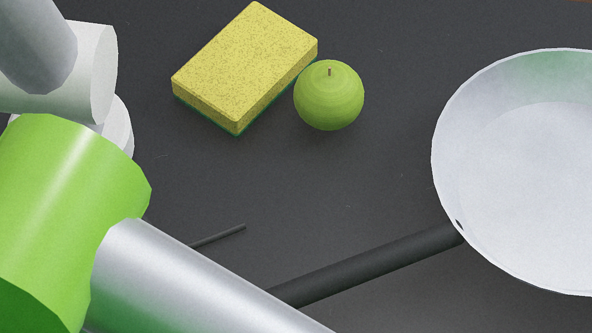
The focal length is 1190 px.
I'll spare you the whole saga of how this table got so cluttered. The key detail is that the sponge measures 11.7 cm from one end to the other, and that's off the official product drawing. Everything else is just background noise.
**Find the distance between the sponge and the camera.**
Depth: 102.5 cm.

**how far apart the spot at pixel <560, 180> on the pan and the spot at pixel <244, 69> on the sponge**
28.4 cm

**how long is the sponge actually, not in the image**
11.7 cm.

